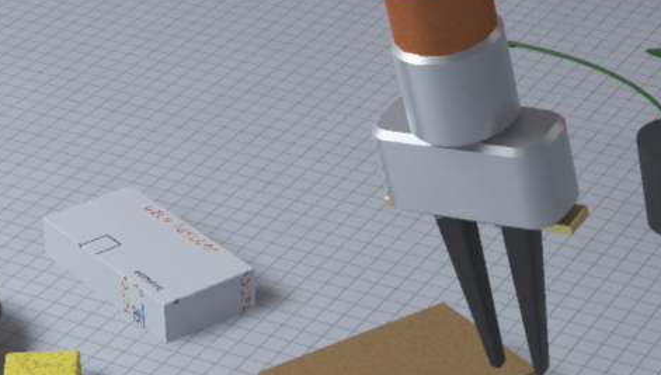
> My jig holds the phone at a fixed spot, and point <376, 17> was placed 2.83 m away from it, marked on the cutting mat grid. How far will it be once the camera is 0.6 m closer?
2.23 m
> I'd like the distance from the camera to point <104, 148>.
2.55 m
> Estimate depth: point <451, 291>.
2.29 m
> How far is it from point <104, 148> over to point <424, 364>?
0.61 m
